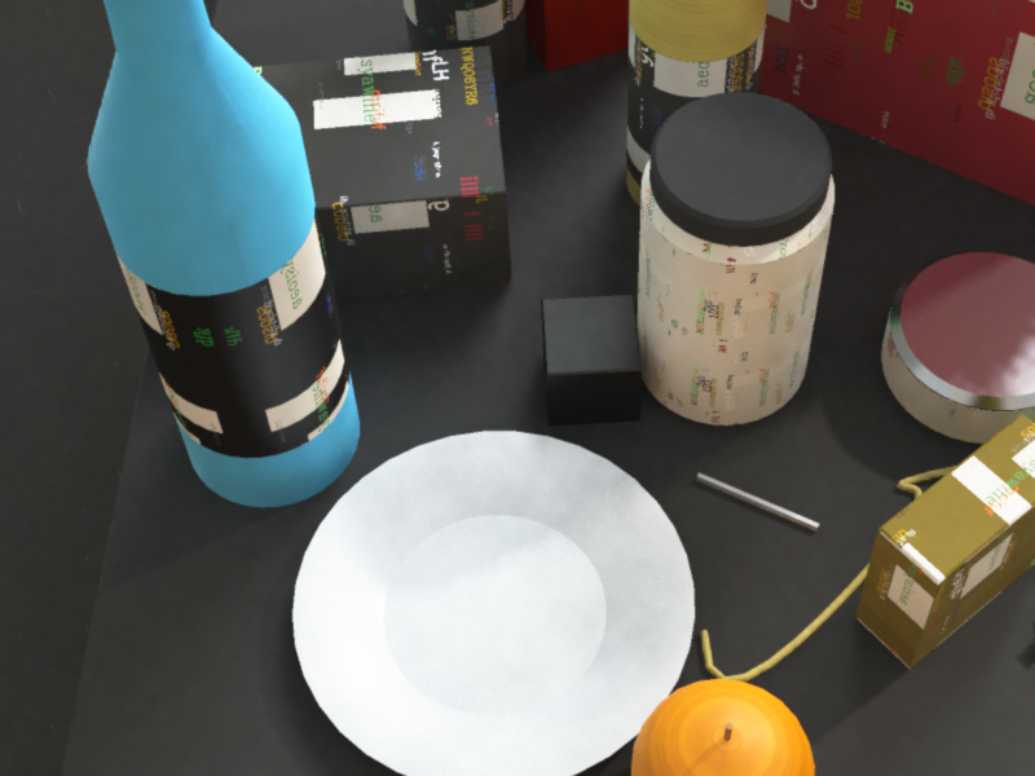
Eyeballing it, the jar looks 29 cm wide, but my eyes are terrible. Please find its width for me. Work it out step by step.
Depth: about 70.5 cm
Edges: (639, 255), (822, 261)
Size in the image = sqrt((822 - 639)^2 + (261 - 255)^2) = 183 px
Focal length: about 1770 px
Physical size = depth * size in the image / focal length = 70.5 * 183 / 1770 = 7.3 cm
